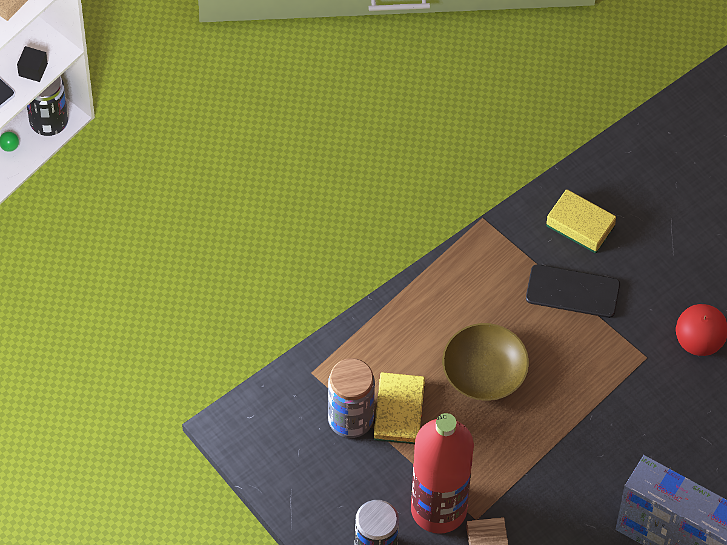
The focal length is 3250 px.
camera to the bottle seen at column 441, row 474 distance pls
15.9 ft
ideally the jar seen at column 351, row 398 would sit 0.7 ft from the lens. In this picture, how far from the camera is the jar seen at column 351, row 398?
16.4 ft
